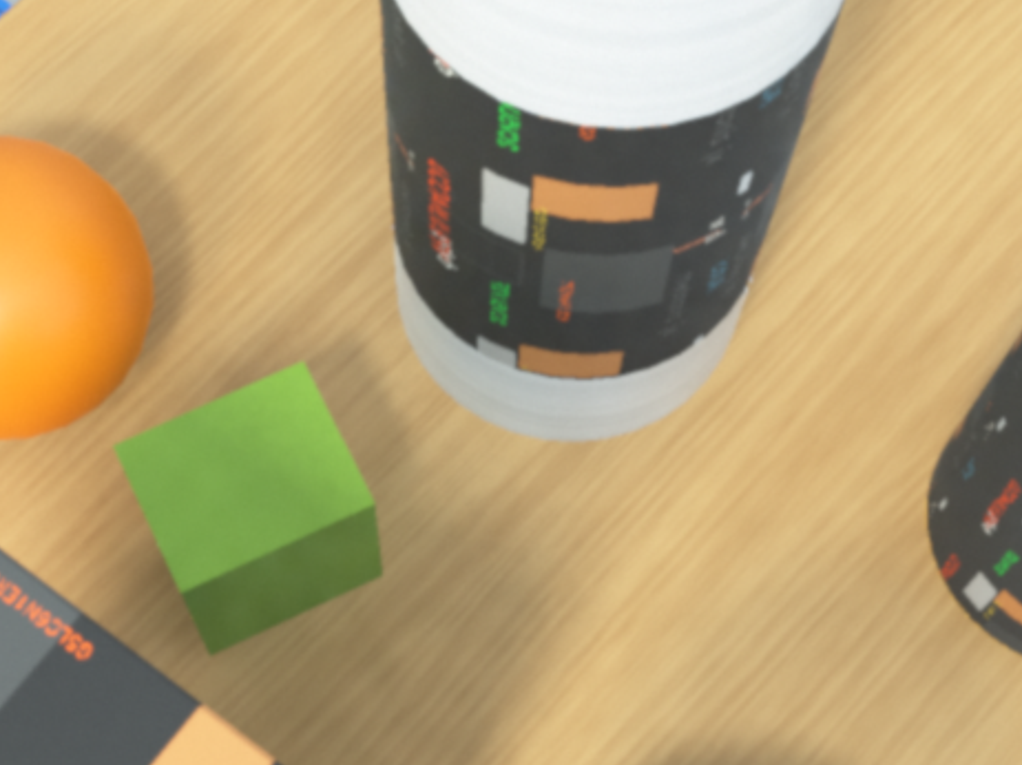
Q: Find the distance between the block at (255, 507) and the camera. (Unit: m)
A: 0.427 m
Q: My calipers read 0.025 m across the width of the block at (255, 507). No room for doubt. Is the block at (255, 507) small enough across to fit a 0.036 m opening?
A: yes
